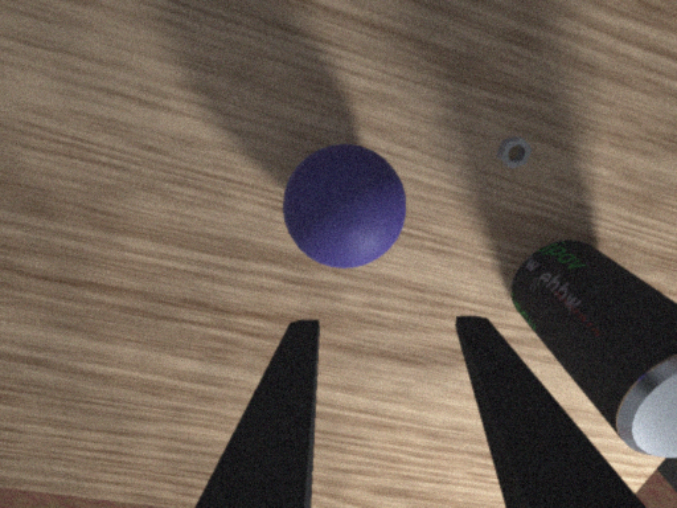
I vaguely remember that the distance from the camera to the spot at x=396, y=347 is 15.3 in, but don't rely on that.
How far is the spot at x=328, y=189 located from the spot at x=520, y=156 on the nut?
5.1 in
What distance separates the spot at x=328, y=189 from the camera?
7.8 in
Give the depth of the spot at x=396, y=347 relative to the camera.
12.4 in
